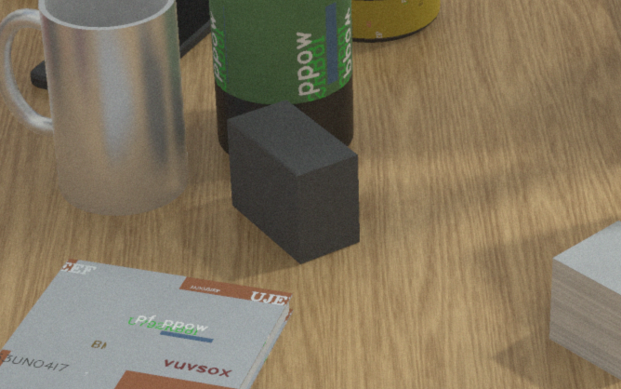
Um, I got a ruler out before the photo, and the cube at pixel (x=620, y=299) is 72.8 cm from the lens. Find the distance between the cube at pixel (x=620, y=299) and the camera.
You said it's 72.8 cm.
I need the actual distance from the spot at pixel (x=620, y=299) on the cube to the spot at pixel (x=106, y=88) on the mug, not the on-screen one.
22.6 cm
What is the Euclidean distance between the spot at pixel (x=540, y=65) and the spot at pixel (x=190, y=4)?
I get 17.5 cm.
